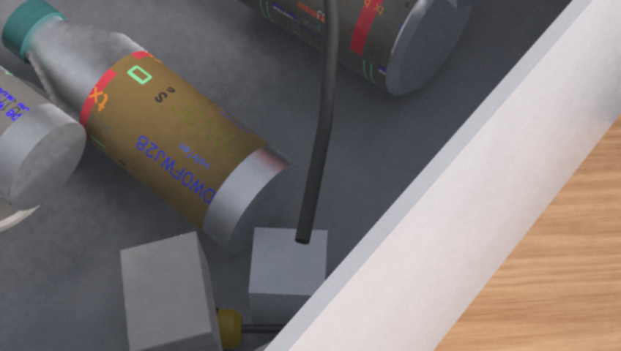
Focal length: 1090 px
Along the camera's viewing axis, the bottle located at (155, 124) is 48.5 cm out.
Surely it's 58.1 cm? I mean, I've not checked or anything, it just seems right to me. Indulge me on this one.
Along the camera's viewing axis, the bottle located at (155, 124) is 48.5 cm out.
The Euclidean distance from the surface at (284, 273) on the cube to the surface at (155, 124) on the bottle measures 8.8 cm.
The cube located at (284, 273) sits 47.2 cm from the camera.
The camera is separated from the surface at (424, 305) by 42.2 cm.
